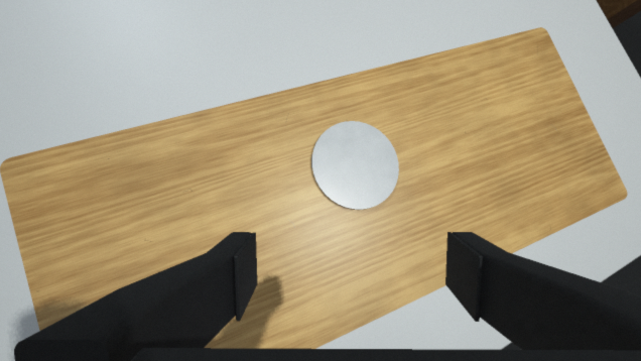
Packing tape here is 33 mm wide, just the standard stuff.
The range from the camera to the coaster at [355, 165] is 365 mm.
